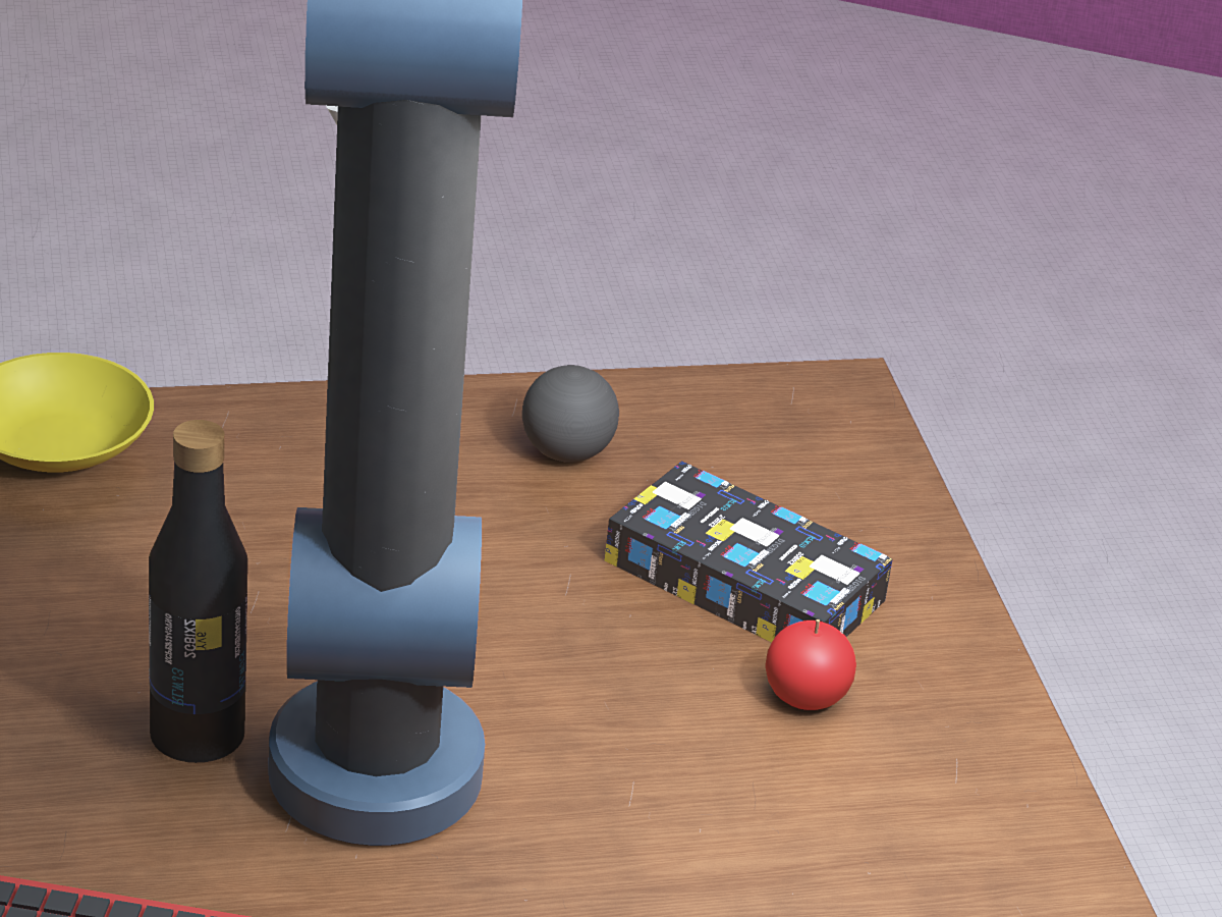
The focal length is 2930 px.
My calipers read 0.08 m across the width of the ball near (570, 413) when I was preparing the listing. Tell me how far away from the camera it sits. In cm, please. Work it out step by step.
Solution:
Physical size ≈ 8.0 cm, as given
Edges: (536, 447), (604, 379)
Apparent size = √((604 - 536)² + (447 - 379)²) = 96 px
Distance from the camera = focal length × physical size / apparent size = 2930 × 8.0 / 96 = 244.2 cm
